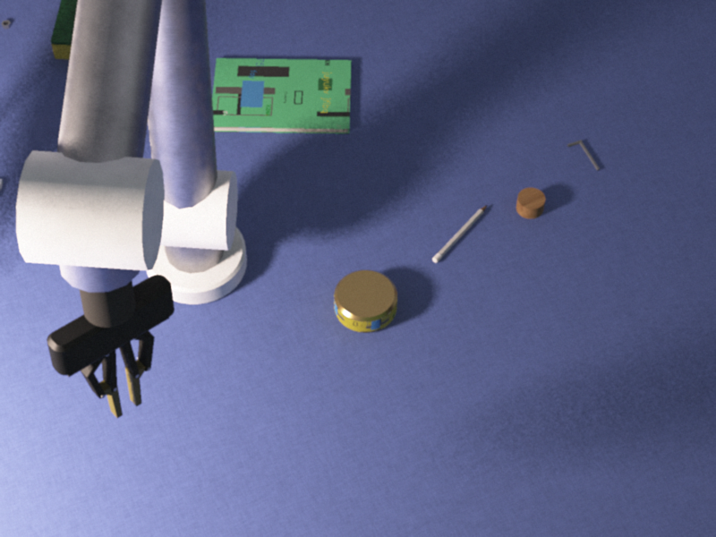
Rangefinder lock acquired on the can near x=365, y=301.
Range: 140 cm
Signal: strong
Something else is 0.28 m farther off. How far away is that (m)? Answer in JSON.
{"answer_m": 1.68}
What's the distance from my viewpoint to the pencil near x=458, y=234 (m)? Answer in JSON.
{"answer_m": 1.47}
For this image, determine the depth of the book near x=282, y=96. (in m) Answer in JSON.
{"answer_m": 1.59}
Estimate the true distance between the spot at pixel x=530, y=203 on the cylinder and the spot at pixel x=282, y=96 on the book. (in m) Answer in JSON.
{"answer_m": 0.31}
